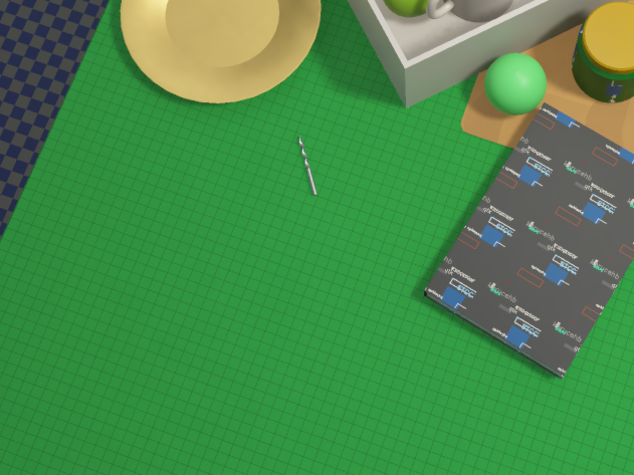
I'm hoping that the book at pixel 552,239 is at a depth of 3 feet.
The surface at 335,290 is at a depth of 5 feet.
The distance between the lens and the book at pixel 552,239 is 5 feet.
